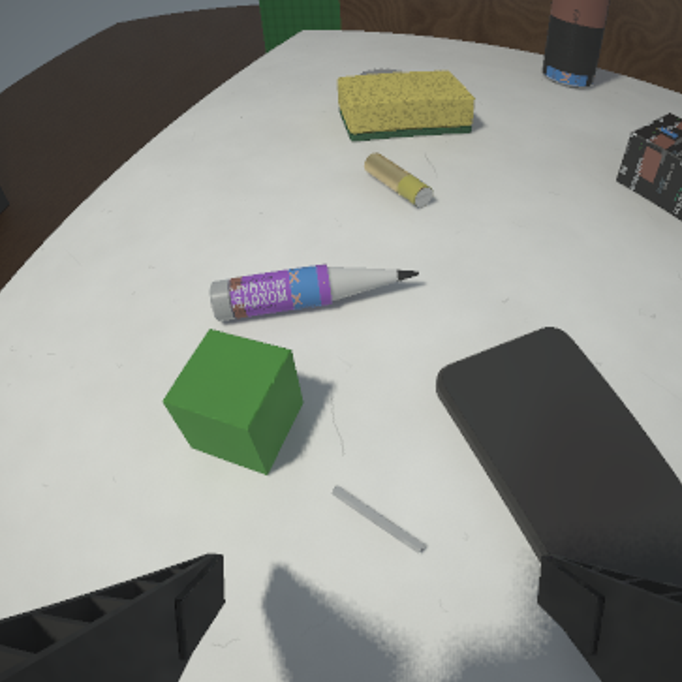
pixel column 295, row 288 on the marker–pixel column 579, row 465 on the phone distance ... 14 centimetres
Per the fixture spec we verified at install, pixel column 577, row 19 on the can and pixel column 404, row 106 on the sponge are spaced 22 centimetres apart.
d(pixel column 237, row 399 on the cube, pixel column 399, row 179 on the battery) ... 18 centimetres
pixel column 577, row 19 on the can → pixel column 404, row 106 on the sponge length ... 22 centimetres
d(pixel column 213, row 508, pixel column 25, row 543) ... 9 centimetres
